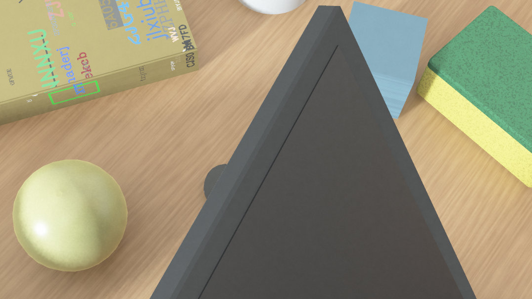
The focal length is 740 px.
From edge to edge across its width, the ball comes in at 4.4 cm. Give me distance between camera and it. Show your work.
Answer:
Actual size = 4.4 cm (given)
Edge pixels: (12, 215), (127, 215)
Size in the image = 127 - 12 = 115 px
Distance from the camera = focal length * actual size / size in the image = 740 * 4.4 / 115 = 28.3 cm
